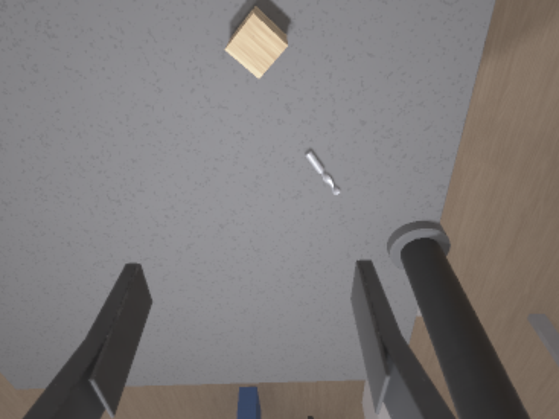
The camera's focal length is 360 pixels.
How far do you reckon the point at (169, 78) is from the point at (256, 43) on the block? 12.3 centimeters.
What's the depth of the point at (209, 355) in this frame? 76.3 centimeters.
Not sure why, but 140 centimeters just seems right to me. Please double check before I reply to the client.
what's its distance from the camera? 76.3 centimeters.
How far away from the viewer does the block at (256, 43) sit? 34.2 centimeters.
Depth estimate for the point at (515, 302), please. 216.3 centimeters.
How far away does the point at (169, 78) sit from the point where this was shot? 40.6 centimeters.
